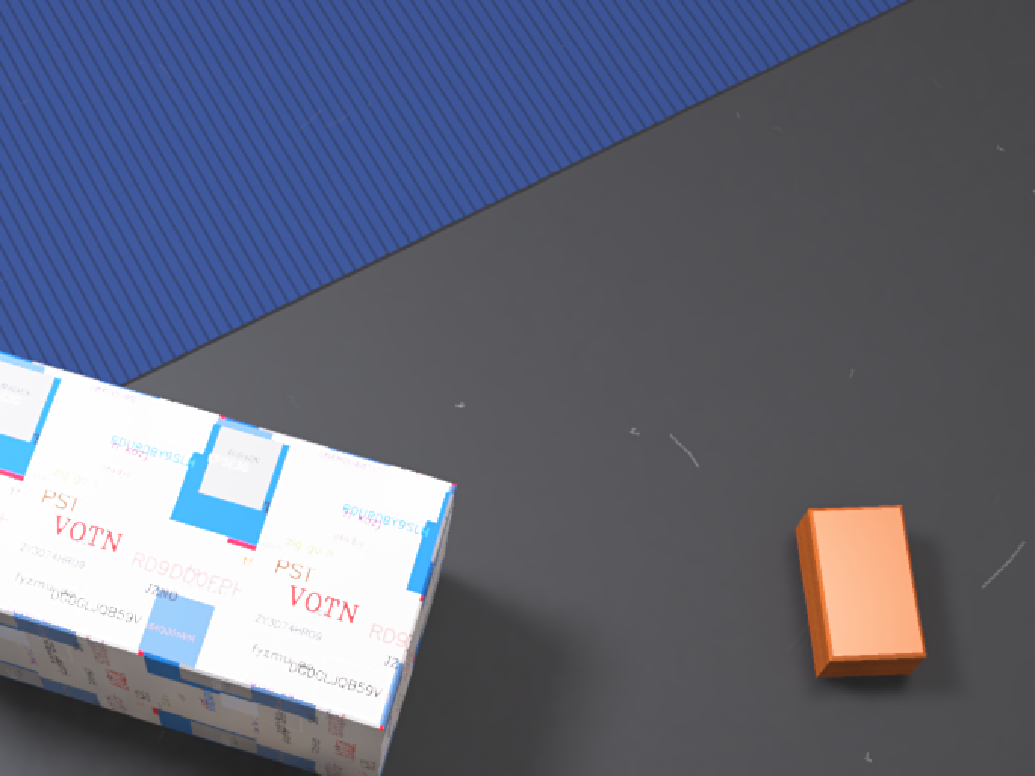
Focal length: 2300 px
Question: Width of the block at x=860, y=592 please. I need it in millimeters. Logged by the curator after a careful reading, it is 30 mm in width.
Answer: 30 mm

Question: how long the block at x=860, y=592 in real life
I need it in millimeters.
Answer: about 46 mm

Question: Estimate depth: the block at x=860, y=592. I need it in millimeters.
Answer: about 635 mm

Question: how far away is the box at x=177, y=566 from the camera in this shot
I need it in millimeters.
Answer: about 579 mm

